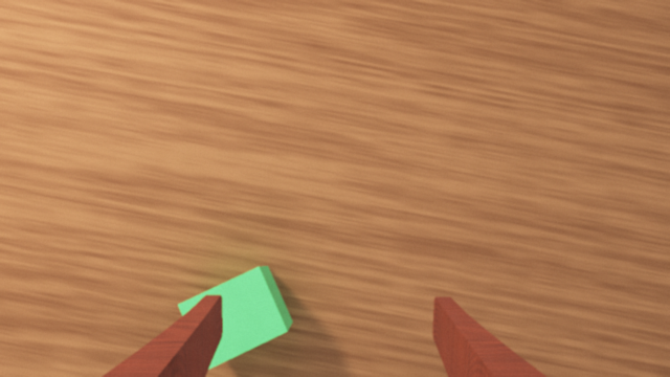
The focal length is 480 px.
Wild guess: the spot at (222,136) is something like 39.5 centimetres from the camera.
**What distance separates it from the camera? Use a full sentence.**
The z-distance from the camera to the spot at (222,136) is 28.4 centimetres.

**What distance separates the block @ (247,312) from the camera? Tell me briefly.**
The camera depth at the block @ (247,312) is 23.3 centimetres.

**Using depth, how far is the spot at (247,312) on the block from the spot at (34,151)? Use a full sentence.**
A straight line from the spot at (247,312) on the block to the spot at (34,151) would be 16.4 centimetres long.

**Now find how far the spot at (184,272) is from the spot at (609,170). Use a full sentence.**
The Euclidean distance from the spot at (609,170) to the spot at (184,272) measures 25.6 centimetres.

